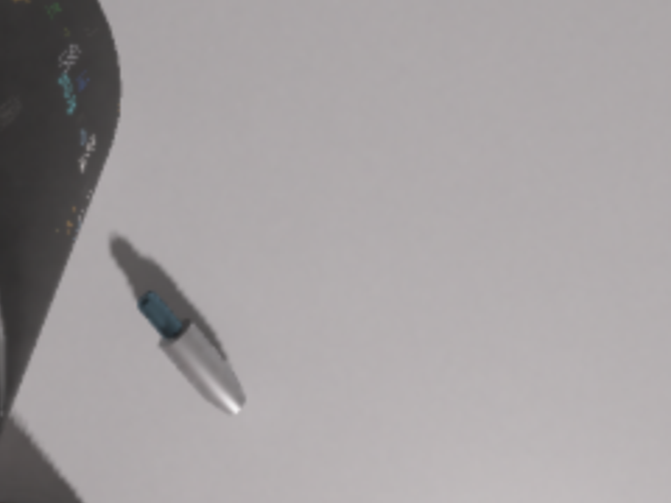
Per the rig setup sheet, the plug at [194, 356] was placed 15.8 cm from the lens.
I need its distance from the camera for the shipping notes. 15.8 cm
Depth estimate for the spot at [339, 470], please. Approx. 18.1 cm
